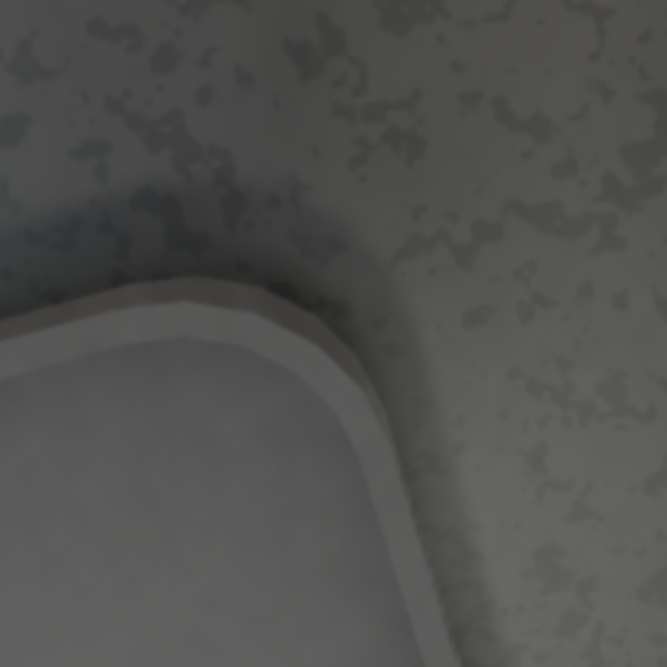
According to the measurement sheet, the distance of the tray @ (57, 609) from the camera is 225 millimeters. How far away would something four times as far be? 900 millimeters
